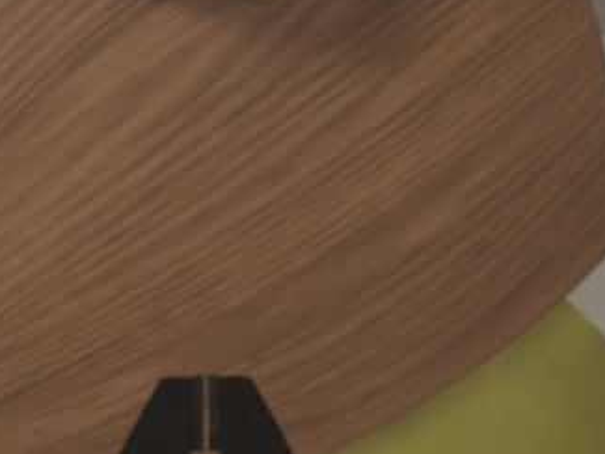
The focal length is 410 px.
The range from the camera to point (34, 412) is 20 cm.
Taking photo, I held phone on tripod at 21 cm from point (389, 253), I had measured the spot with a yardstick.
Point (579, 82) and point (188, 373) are 28 cm apart.
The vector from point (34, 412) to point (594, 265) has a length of 42 cm.
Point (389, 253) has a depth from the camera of 21 cm.
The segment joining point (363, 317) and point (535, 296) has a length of 14 cm.
